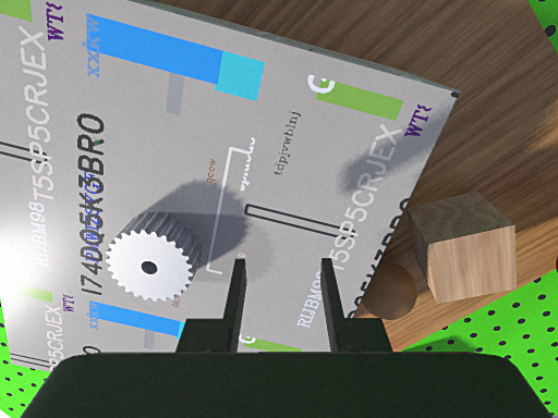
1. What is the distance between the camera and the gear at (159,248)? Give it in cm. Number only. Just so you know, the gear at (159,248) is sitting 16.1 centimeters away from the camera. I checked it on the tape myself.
16.1
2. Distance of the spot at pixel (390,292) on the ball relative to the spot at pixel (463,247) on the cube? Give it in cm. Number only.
5.8
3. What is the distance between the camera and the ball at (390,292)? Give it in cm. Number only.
24.1
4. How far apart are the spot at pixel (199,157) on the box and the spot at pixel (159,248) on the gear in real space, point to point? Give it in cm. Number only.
4.7
